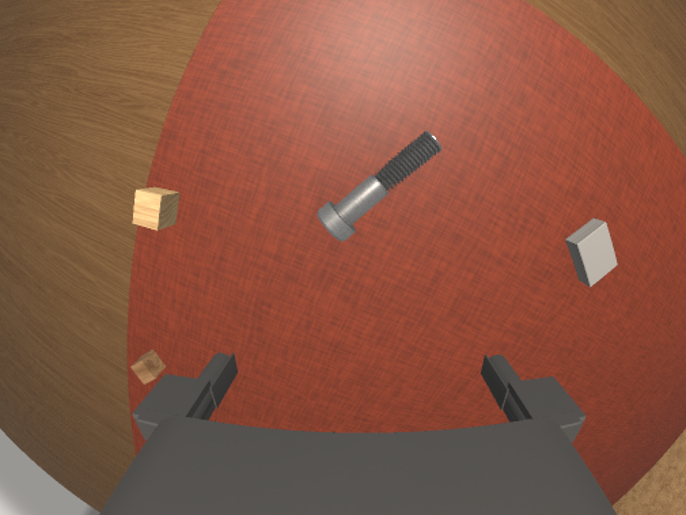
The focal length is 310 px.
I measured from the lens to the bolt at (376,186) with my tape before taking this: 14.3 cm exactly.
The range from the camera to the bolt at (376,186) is 14.3 cm.
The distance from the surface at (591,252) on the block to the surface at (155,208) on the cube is 25.2 cm.
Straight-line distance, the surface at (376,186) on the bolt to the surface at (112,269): 117.1 cm.
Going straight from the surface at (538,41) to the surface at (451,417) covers 26 cm.
